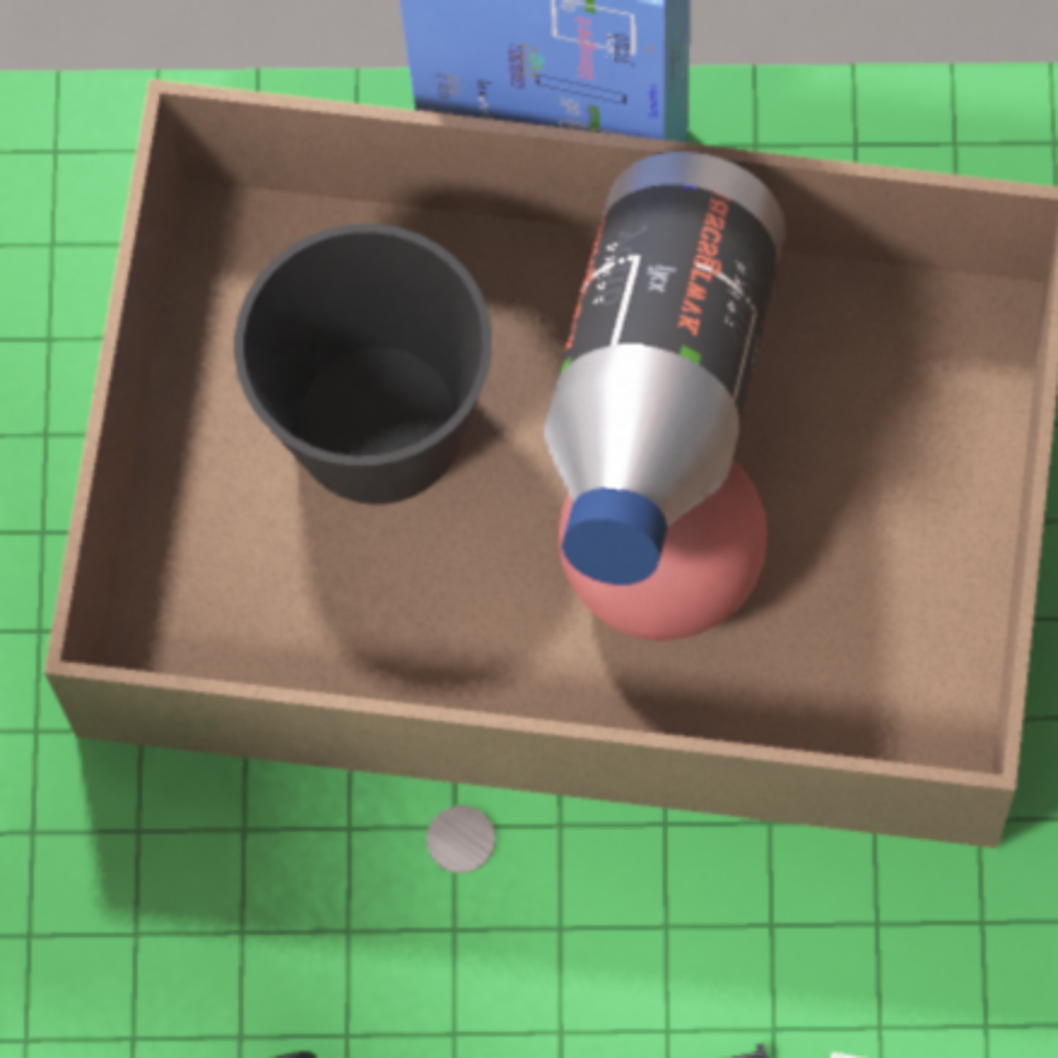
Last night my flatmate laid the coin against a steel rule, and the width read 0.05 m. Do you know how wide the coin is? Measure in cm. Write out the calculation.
Real size ≈ 5.0 cm (from the question)
Answer: 5.0 cm
